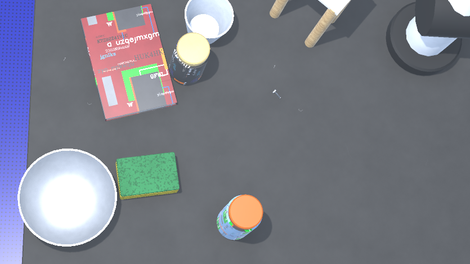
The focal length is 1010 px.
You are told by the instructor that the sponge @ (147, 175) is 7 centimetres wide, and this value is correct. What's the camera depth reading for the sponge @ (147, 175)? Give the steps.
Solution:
True span = 7.0 cm (as stated)
Edges: (144, 155), (149, 195)
Span in the image = sqrt((149 - 144)^2 + (195 - 155)^2) = 40 px
Depth = focal length * true span / span in the image = 1010 * 7.0 / 40 = 176.8 cm
